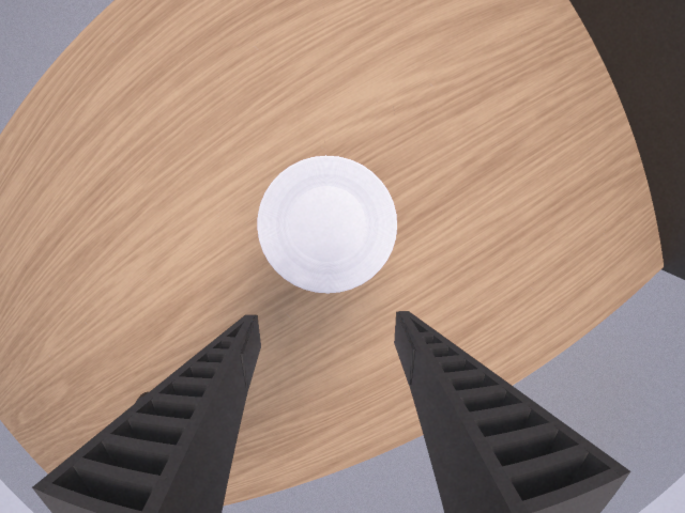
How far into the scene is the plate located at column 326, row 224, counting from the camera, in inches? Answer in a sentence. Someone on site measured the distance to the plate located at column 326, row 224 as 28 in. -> The camera is separated from the plate located at column 326, row 224 by 28 in.
